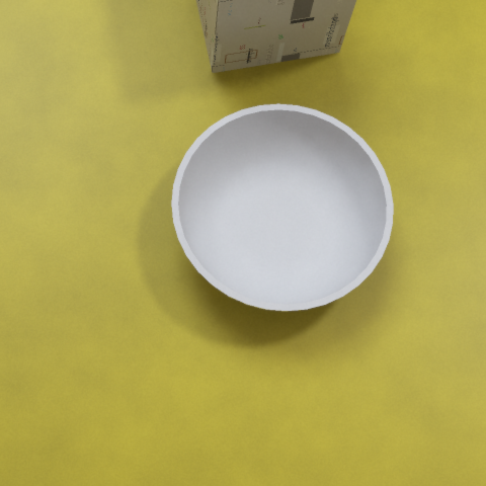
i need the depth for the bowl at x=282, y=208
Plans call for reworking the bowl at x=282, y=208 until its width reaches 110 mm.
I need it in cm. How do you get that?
Physical size ≈ 9.8 cm
Edges: (172, 207), (392, 207)
Apparent size = 392 - 172 = 220 px
Focal length ≈ 1000 px
Distance from the camera = focal length * physical size / apparent size = 1000 * 9.8 / 220 = 44.5 cm
